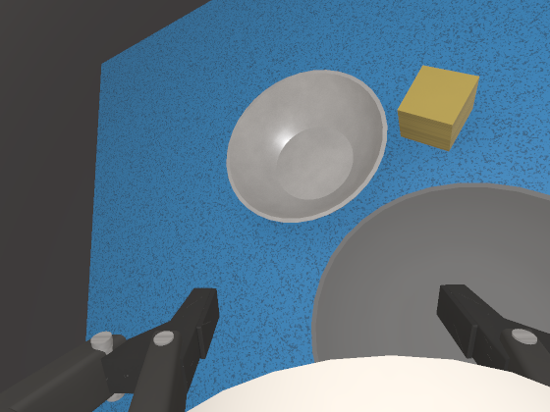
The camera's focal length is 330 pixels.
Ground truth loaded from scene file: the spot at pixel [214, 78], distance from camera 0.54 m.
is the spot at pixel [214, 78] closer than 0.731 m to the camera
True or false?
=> True.
